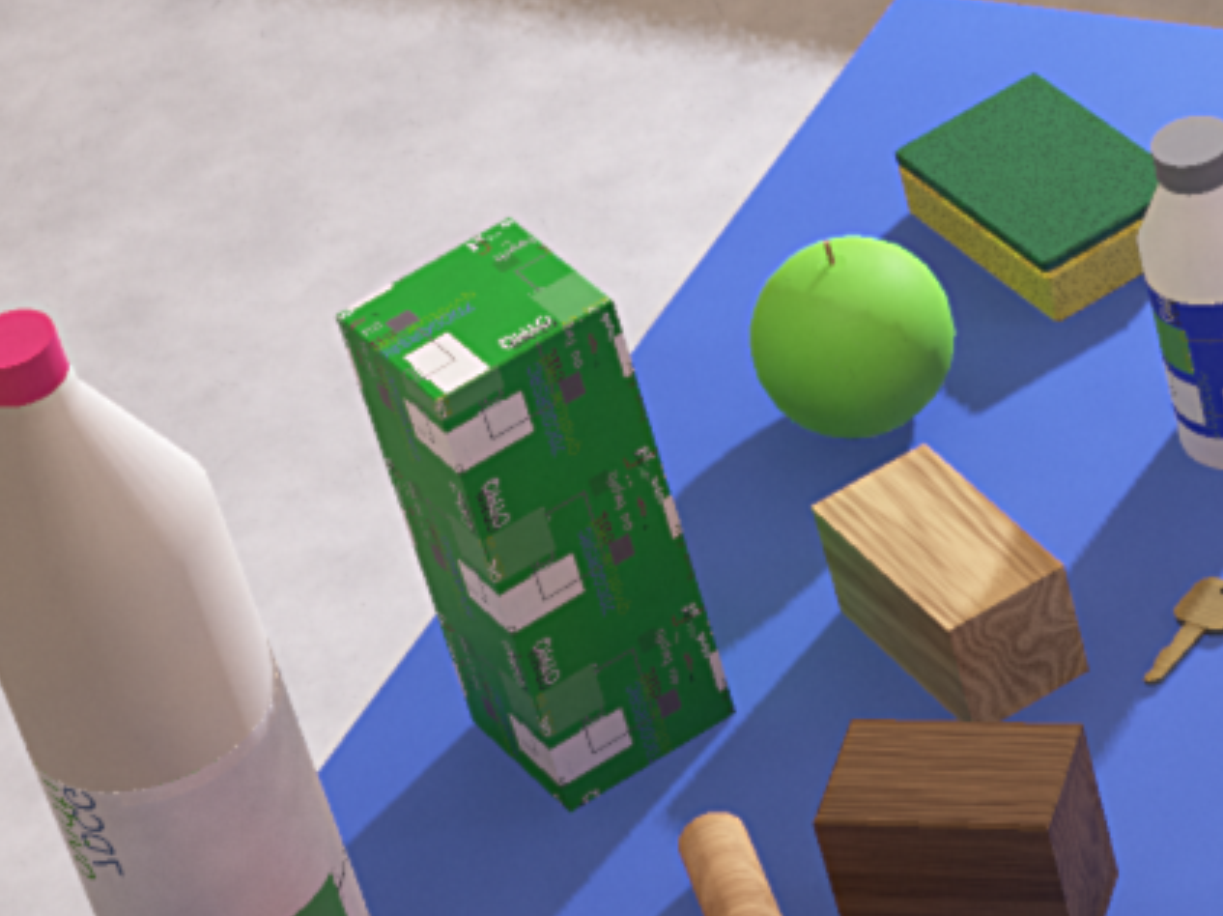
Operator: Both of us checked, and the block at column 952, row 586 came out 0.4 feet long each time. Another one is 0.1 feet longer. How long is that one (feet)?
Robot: 0.5
